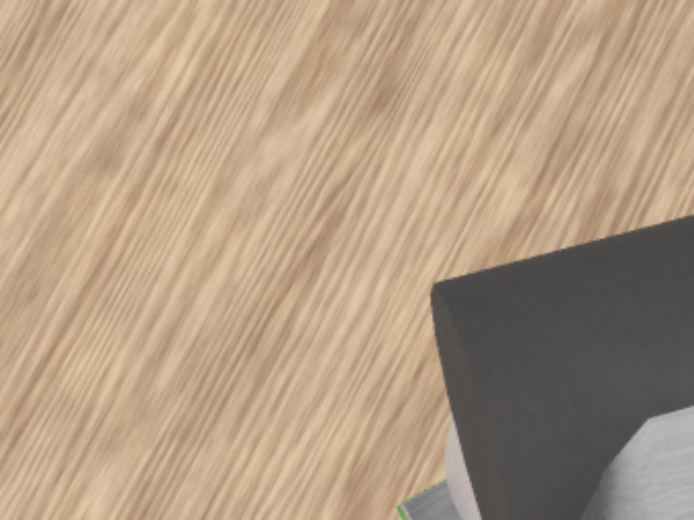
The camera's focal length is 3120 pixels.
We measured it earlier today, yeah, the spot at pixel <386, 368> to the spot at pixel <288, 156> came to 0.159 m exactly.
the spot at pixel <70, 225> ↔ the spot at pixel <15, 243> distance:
0.037 m.
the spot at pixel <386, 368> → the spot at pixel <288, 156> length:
0.159 m.
